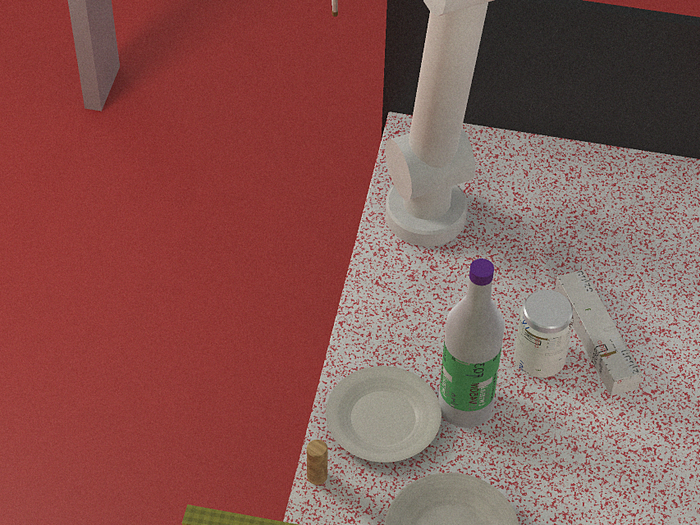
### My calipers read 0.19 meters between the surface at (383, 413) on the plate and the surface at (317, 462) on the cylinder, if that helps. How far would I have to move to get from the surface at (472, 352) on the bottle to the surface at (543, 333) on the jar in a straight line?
0.19 meters

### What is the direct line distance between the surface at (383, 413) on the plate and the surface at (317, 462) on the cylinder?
0.19 meters

